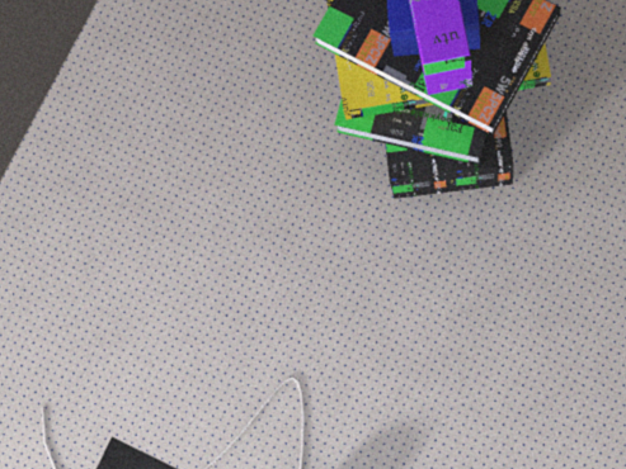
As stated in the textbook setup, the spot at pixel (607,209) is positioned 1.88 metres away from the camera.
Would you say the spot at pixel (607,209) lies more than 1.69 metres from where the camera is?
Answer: Yes
